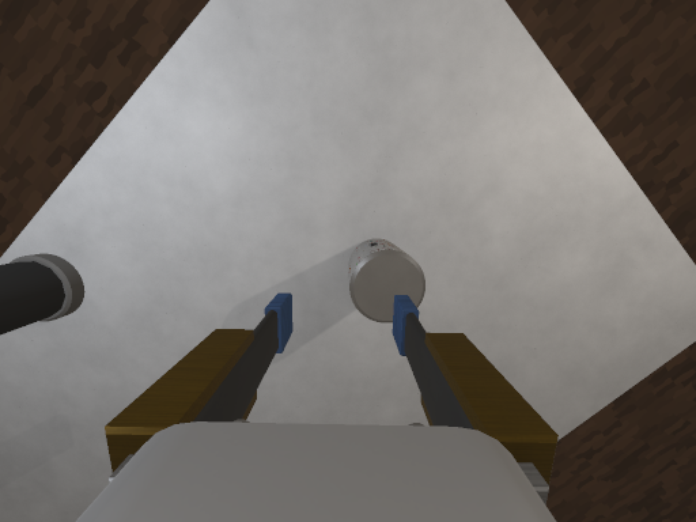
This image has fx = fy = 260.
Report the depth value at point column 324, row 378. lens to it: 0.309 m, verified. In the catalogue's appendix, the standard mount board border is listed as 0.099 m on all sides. 0.309 m
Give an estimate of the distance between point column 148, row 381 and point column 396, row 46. about 0.444 m
